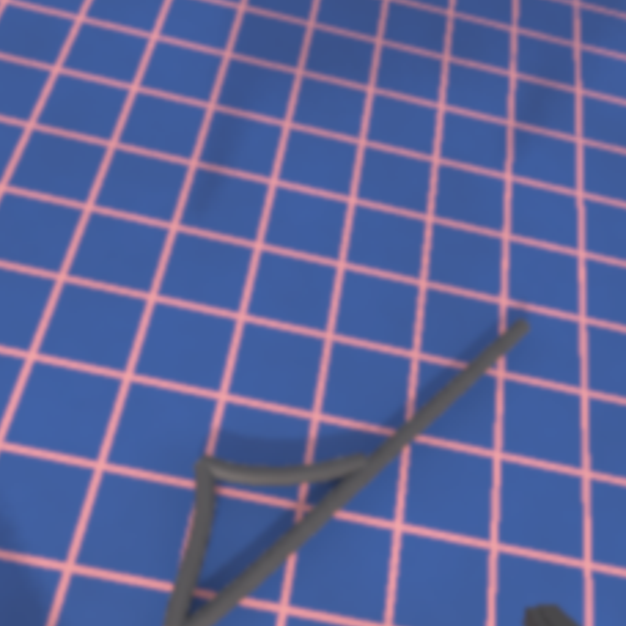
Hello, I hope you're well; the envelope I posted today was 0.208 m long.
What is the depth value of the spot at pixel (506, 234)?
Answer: 0.272 m.
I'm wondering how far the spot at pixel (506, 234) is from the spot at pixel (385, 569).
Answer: 0.159 m.
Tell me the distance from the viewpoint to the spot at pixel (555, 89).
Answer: 0.332 m.
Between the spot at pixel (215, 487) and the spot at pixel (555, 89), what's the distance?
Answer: 0.268 m.
